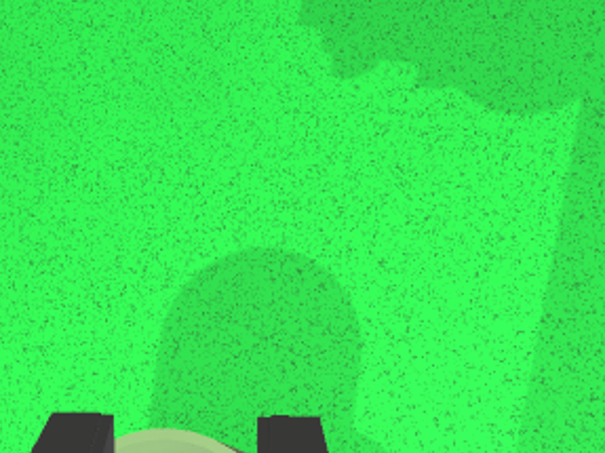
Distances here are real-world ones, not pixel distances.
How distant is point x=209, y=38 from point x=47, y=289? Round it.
13 cm
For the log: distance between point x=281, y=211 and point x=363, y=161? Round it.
4 cm
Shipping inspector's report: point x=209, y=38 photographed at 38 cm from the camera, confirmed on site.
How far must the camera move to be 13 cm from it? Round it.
25 cm
